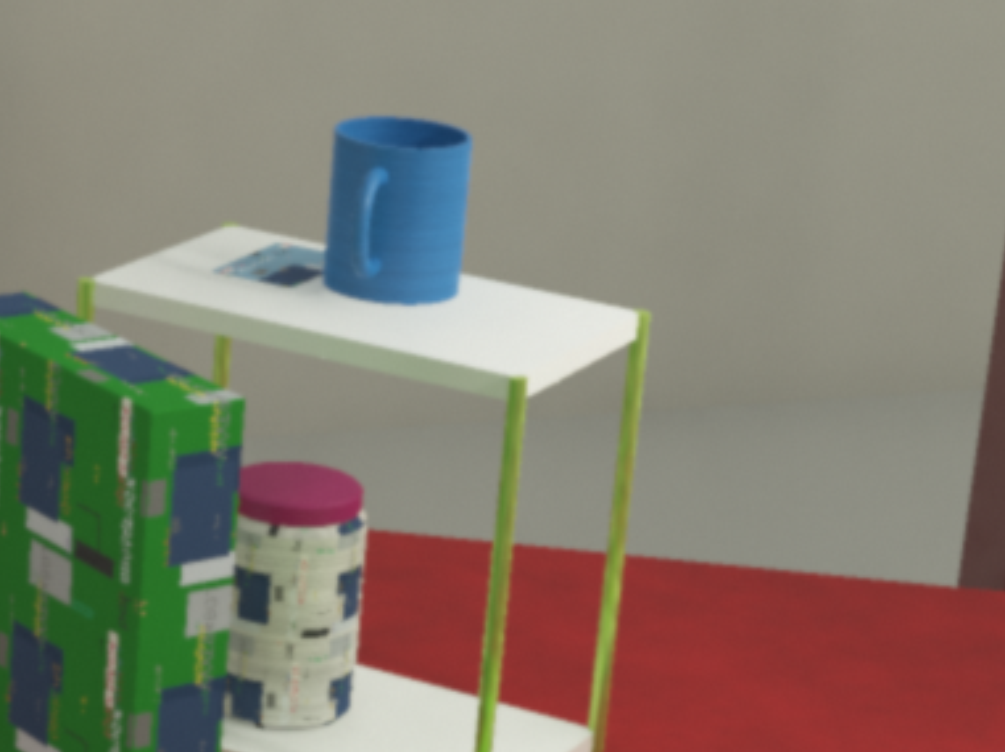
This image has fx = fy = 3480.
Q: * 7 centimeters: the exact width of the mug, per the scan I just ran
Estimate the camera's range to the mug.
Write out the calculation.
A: Actual span ≈ 7.0 cm (your figure)
Edge pixels: (330, 205), (465, 216)
Span in the image = √((465 - 330)² + (216 - 205)²) = 135 px
Depth = focal length · actual span / span in the image = 3480 · 7.0 / 135 = 180.4 cm
